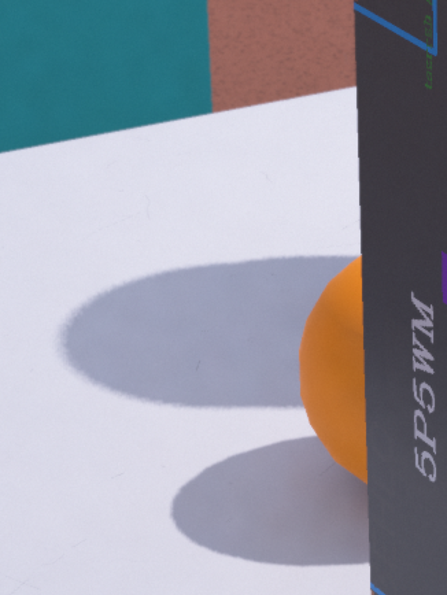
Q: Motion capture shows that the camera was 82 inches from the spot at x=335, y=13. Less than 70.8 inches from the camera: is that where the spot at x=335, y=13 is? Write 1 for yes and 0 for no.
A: 0
